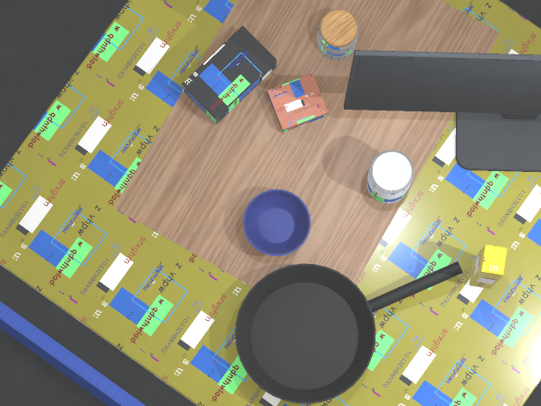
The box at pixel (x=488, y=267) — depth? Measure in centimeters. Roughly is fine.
322 centimeters.
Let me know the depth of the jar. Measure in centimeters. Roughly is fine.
335 centimeters.
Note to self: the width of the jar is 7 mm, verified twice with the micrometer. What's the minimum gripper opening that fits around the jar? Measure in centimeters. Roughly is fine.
It looks closer to 7 centimeters, so I'd double-check that 7 mm.
